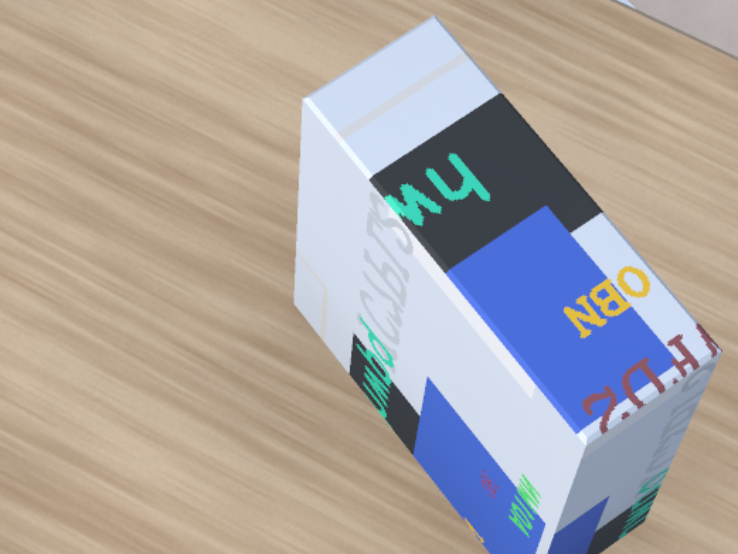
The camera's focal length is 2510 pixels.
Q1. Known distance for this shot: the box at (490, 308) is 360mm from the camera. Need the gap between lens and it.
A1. 360mm

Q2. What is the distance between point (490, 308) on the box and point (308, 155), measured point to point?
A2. Approx. 44mm

